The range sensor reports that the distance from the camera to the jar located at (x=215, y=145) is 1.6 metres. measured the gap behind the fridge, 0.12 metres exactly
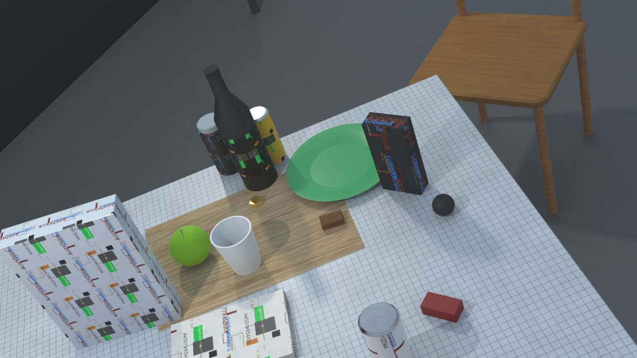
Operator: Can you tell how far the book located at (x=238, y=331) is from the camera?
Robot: about 1.33 metres
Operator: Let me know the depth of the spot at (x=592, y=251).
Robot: about 2.19 metres
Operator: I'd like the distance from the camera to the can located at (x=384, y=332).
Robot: about 1.12 metres
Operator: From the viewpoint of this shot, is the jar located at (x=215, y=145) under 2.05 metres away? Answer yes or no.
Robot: yes
